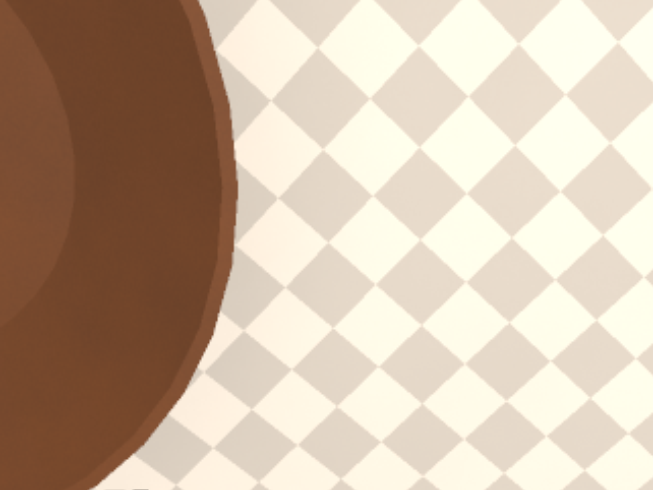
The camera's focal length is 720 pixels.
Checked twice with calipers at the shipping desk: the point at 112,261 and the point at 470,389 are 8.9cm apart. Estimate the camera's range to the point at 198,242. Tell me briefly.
14.6cm.
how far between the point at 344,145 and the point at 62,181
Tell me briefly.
6.1cm
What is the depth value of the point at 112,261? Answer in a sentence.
The camera is 16.2cm from the point at 112,261.
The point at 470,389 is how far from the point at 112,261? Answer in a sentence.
It comes to 8.9cm.
